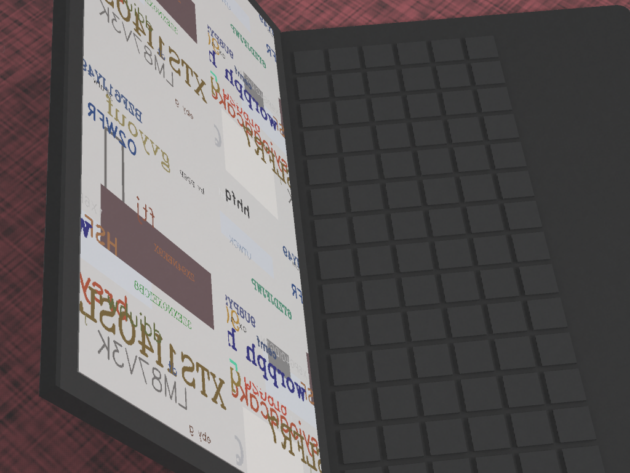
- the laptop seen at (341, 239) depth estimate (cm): 58
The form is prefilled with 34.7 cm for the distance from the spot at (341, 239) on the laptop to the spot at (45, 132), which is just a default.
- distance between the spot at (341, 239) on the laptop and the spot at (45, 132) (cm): 17.7
